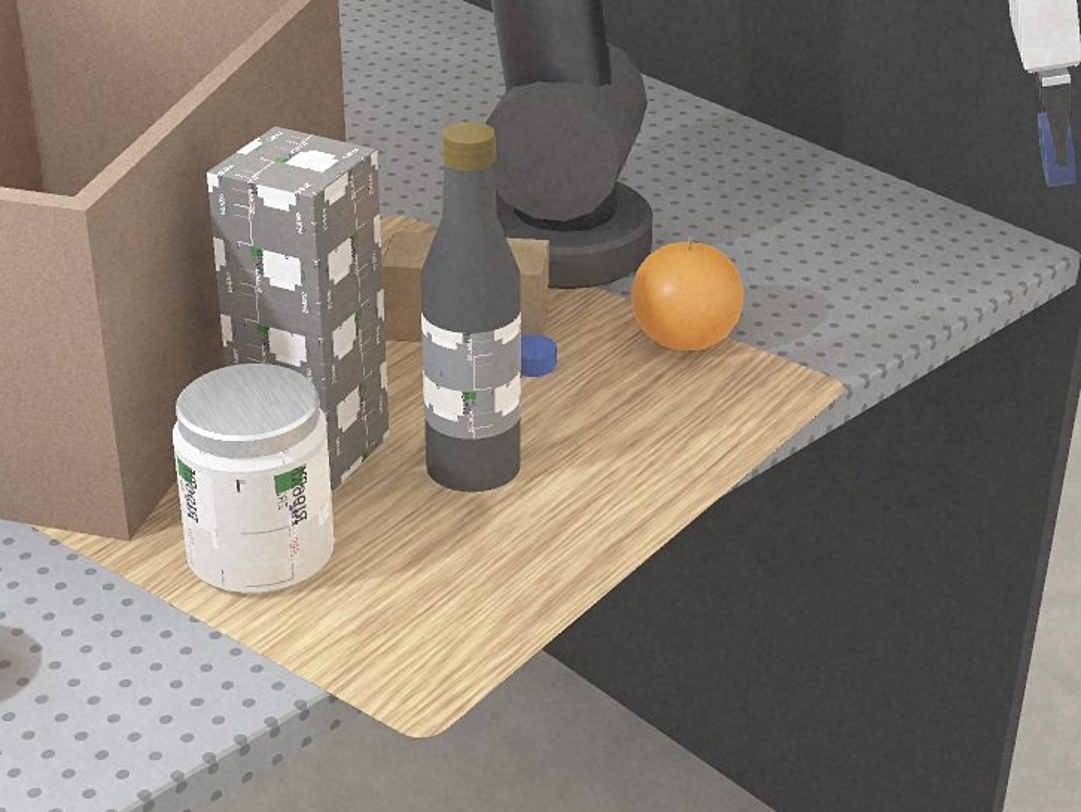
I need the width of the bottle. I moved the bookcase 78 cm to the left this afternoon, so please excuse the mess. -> 5.8 cm
